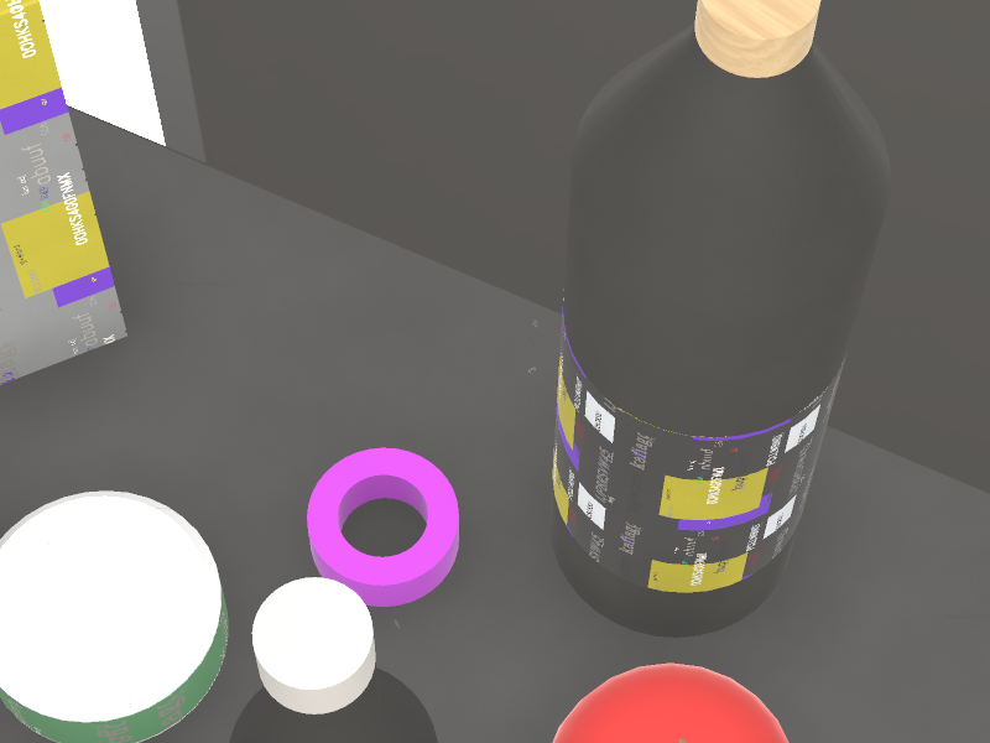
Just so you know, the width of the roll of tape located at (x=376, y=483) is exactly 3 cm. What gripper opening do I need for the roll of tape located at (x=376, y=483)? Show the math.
Physical size: about 3.0 cm (given)
Answer: 3.0 cm
